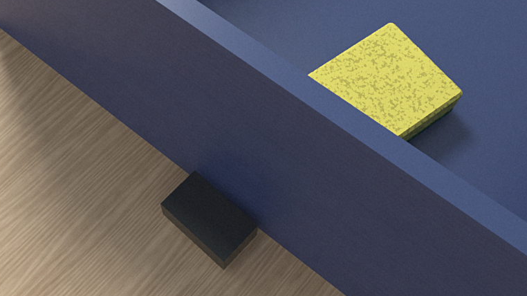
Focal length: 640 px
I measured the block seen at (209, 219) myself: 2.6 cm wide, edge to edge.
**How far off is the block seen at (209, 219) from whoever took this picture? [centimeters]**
around 30.5 cm

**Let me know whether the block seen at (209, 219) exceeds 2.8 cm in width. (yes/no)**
no

